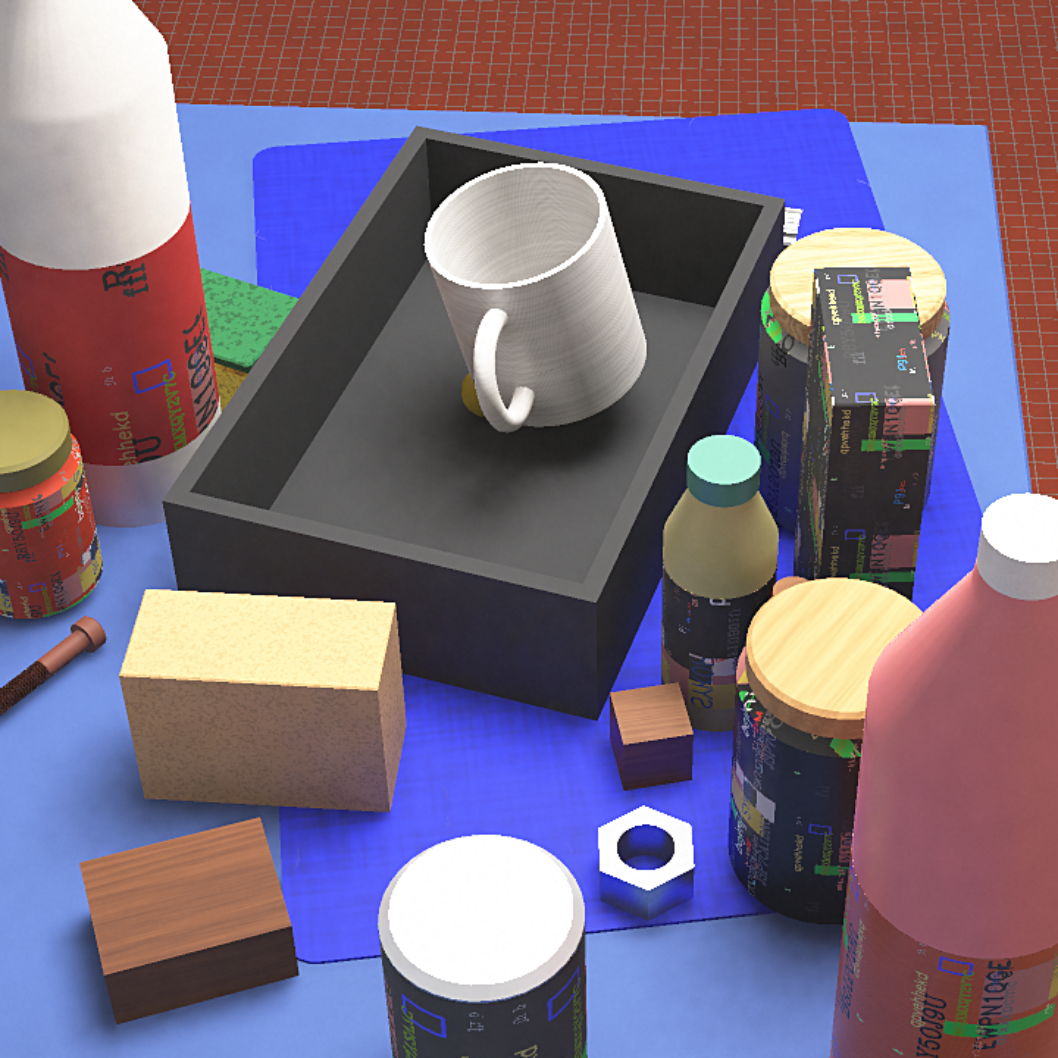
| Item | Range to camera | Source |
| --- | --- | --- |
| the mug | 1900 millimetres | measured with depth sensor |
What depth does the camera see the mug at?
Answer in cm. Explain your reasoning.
Distance from the camera: about 190.0 cm, as given
There's nothing to calculate: the depth is 190.0 cm.
